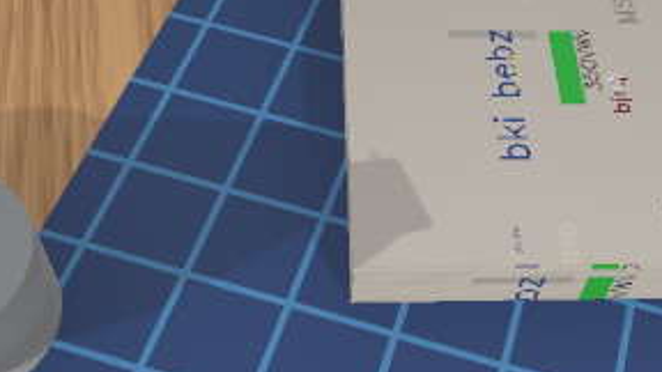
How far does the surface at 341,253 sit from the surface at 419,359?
About 36mm apart.
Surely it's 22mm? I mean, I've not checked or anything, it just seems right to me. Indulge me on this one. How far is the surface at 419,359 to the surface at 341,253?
The distance is about 36mm.
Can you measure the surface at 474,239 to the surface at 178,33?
That's roughly 118mm.
